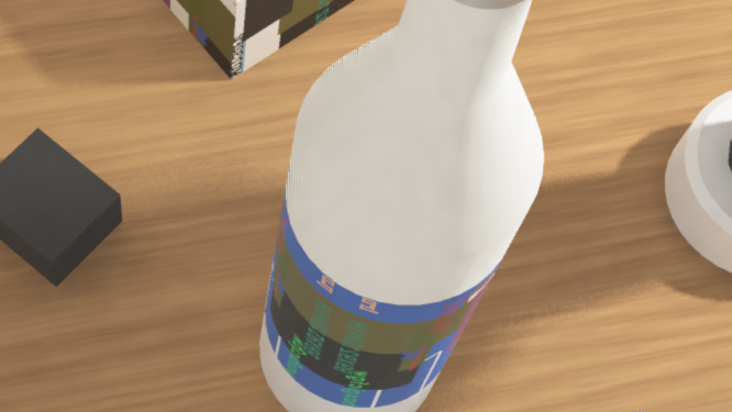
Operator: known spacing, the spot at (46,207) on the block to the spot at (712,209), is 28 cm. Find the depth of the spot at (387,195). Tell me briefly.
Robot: 40.2 cm.
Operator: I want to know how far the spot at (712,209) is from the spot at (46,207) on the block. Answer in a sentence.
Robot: The answer is 28 cm.
